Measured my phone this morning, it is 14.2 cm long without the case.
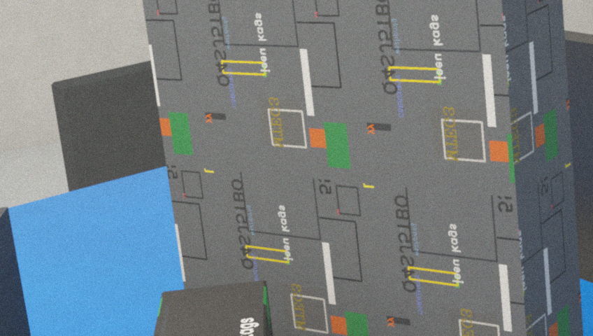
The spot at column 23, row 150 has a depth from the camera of 406.8 cm.
